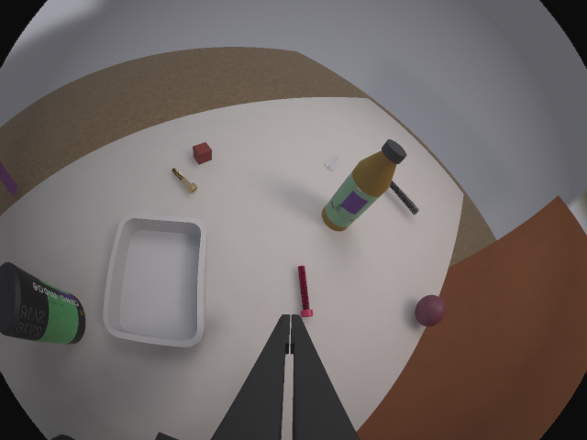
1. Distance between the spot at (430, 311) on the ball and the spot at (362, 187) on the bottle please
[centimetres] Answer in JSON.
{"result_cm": 22.7}
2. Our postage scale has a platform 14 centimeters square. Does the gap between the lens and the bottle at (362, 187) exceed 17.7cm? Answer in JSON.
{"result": true}
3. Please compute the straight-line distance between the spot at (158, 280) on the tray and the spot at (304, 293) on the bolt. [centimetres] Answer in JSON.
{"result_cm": 18.1}
